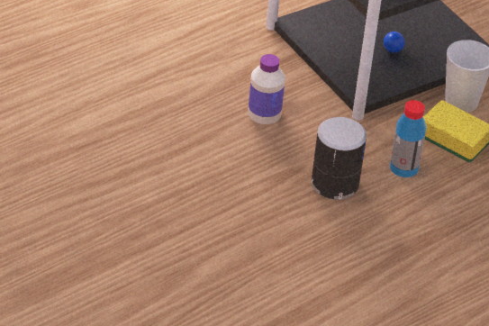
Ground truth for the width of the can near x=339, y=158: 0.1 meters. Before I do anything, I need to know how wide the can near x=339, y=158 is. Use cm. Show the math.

Real size = 10.0 cm (as stated)
Answer: 10.0 cm
